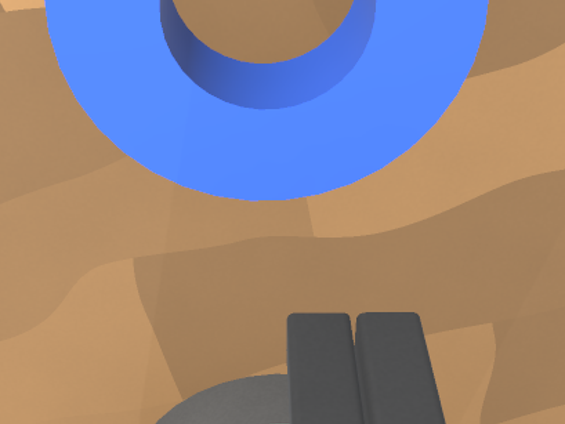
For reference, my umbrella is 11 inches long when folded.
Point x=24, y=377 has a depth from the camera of 7.5 inches.
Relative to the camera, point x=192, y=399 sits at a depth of 7.6 inches.
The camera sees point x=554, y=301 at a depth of 7.3 inches.
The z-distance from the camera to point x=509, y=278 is 7.2 inches.
